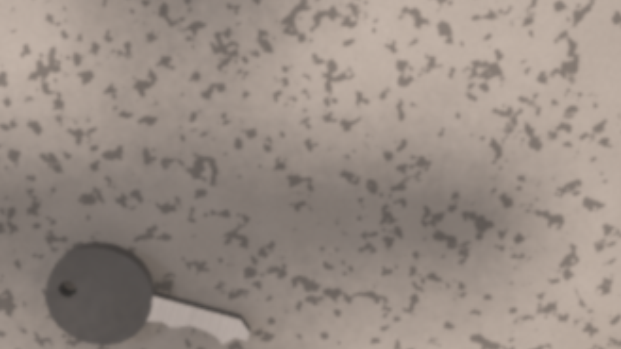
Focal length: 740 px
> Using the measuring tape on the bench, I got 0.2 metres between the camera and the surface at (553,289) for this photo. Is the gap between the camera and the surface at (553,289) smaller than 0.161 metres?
No.
